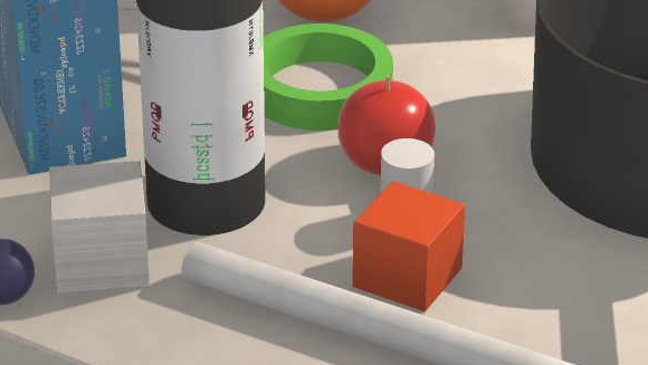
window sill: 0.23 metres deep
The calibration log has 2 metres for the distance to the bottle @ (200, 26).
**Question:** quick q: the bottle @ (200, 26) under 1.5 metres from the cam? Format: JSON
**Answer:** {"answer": false}

